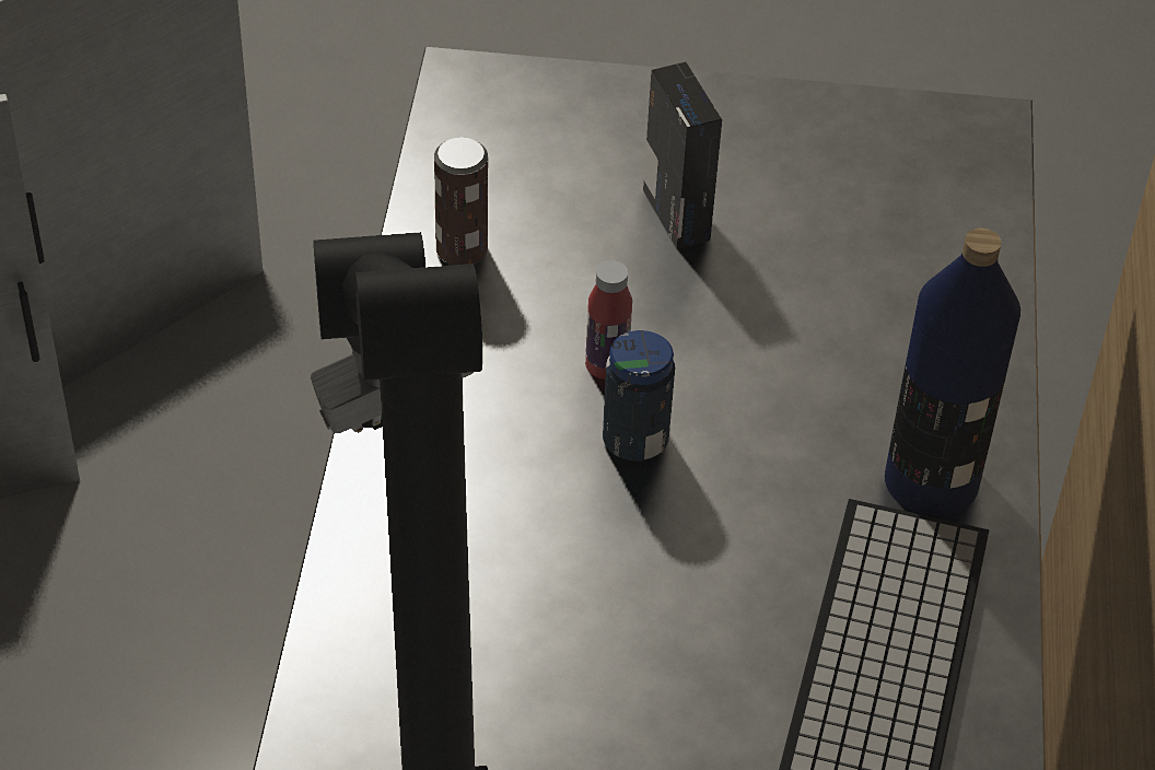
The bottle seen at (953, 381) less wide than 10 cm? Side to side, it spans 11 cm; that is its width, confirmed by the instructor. No
